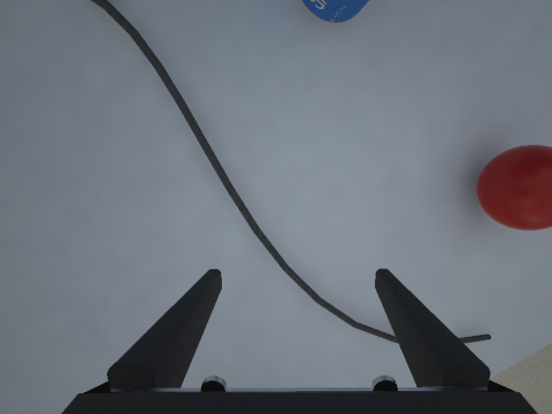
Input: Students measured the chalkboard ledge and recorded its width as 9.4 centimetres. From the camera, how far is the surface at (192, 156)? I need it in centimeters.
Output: approximately 19.2 centimetres
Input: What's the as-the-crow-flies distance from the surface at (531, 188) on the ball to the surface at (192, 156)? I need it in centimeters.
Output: approximately 23.1 centimetres
